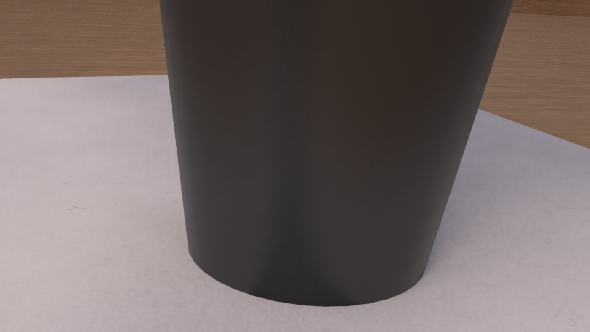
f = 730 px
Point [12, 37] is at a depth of 200cm.
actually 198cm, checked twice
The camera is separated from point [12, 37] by 198cm.
